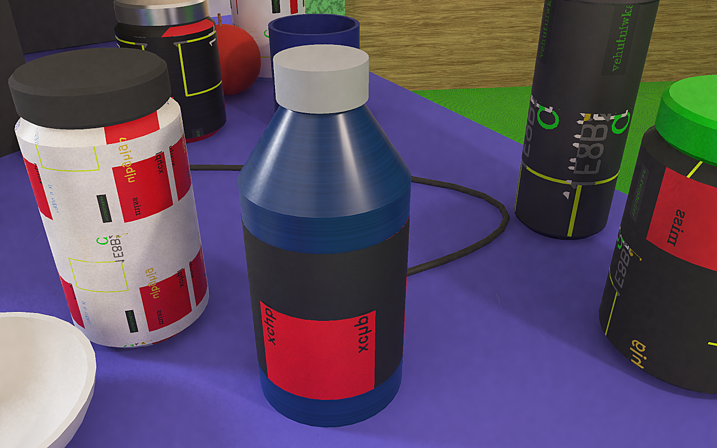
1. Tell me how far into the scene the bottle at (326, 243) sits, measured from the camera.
The bottle at (326, 243) sits about 19.5 cm away.
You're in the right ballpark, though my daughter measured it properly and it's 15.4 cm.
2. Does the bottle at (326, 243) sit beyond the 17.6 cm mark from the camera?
no
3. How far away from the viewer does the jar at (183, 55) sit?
The camera is 34.2 cm from the jar at (183, 55).
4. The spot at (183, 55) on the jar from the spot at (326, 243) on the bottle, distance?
23 cm
